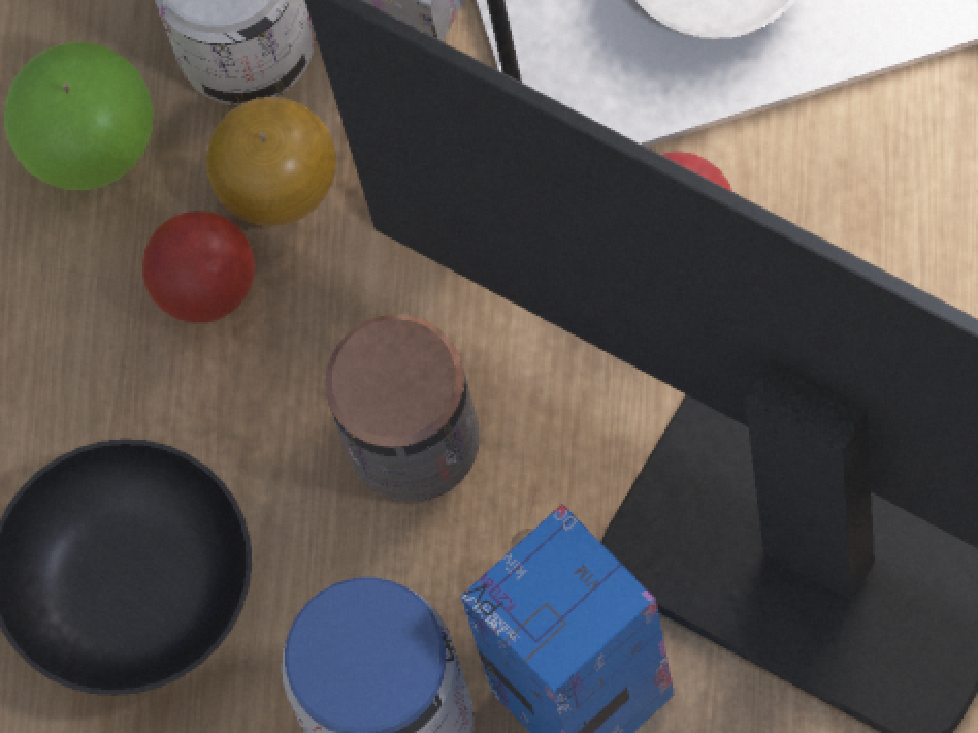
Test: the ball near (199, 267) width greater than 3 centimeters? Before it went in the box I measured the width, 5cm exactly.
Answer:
yep
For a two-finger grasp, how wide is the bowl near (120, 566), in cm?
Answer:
12 centimeters
